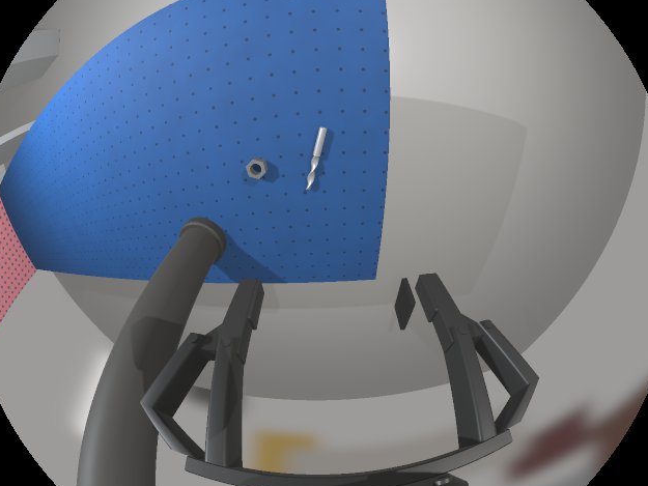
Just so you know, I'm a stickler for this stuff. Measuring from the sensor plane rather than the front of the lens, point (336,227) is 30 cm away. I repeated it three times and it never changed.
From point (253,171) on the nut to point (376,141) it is 15 cm.
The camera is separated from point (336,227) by 30 cm.
